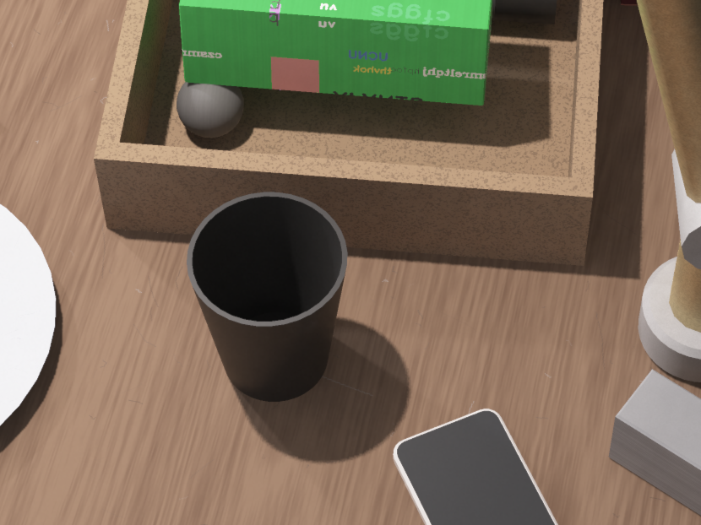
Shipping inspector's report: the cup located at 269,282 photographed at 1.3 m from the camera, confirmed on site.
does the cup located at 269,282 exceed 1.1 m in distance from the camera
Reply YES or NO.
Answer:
YES
